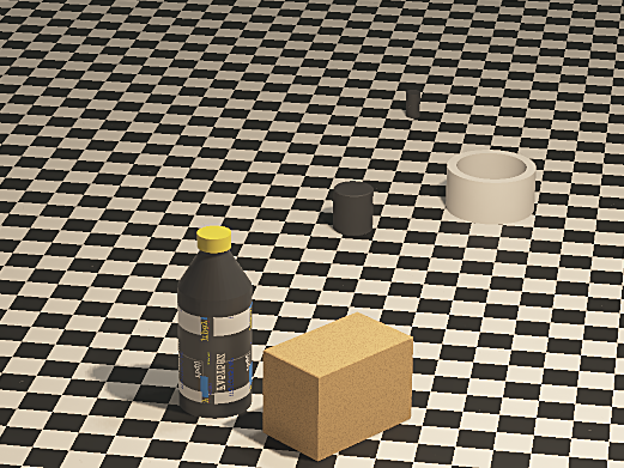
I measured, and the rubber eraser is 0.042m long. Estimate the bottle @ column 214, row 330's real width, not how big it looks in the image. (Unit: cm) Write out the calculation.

Distance ≈ 199.9 cm
Opposite edges: (177, 322), (250, 322)
Span in pixels = 250 − 177 = 73 px
Focal length ≈ 2270 px
True span = distance × span in pixels ÷ focal length = 199.9 × 73 ÷ 2270 = 6.4 cm
